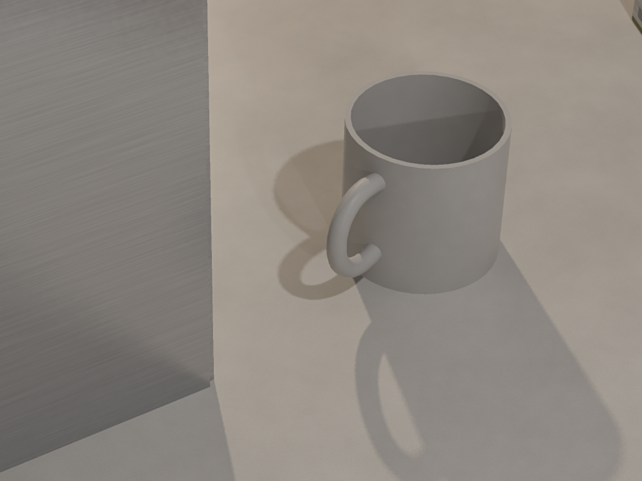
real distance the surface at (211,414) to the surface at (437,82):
0.215 m.
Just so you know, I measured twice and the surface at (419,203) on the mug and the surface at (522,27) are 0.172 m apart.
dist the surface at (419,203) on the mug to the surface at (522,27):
0.172 m.
